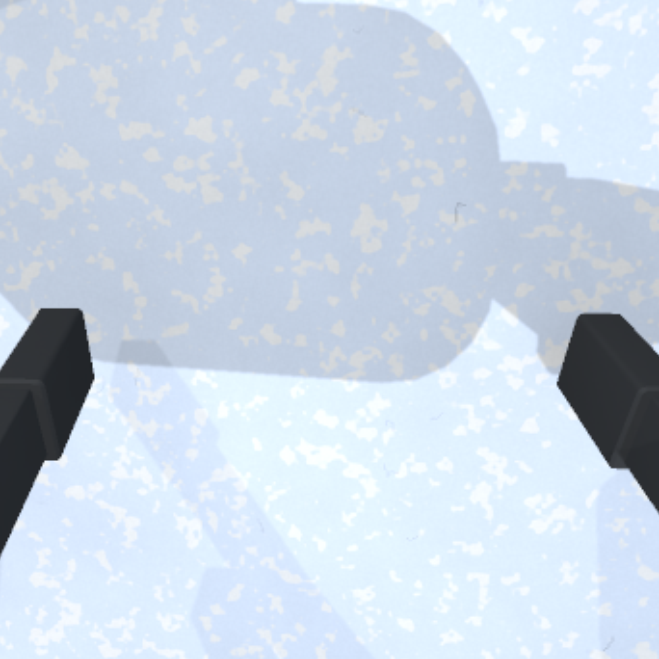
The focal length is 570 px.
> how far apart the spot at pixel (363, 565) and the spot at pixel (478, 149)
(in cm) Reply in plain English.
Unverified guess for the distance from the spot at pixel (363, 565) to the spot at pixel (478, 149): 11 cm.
My estimate is 9 cm.
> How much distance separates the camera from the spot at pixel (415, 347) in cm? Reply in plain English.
12 cm or so.
